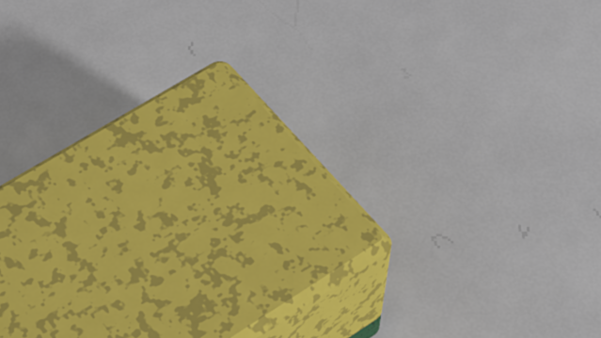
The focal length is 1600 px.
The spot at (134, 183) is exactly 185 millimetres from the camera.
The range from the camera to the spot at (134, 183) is 185 millimetres.
